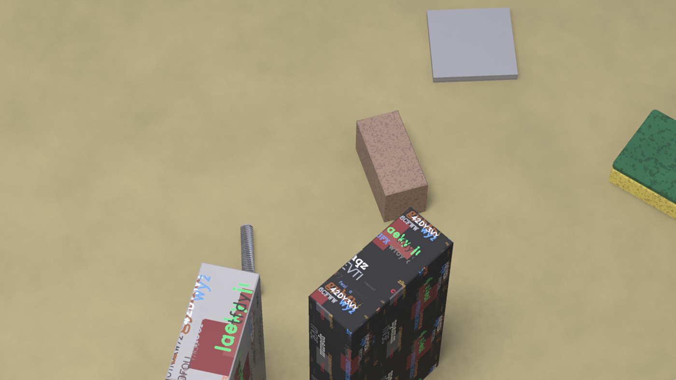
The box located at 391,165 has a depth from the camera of 1.337 m.
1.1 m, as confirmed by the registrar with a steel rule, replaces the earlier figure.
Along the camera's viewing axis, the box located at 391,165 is 1.1 m out.
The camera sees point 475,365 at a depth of 1.064 m.
